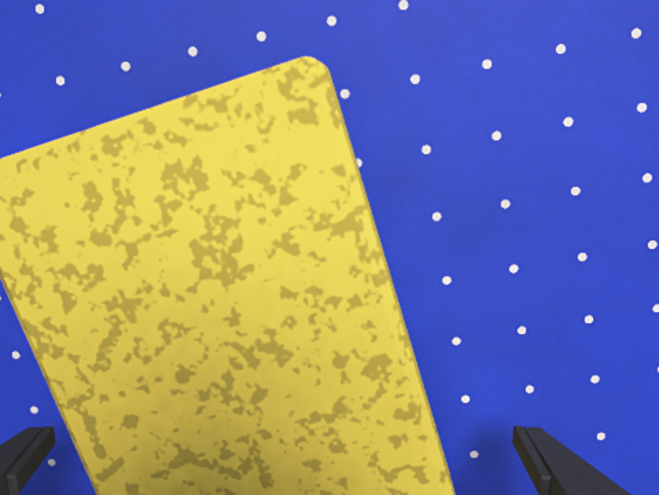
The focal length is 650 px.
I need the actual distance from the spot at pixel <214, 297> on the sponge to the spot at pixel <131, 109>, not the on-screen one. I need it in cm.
5.7 cm
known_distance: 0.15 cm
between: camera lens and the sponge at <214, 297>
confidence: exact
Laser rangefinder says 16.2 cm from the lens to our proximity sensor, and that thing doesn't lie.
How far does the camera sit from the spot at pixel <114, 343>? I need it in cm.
11.7 cm
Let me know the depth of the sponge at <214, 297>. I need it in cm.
That 0.15 cm doesn't fit this picture. I'd estimate 11.4 cm.
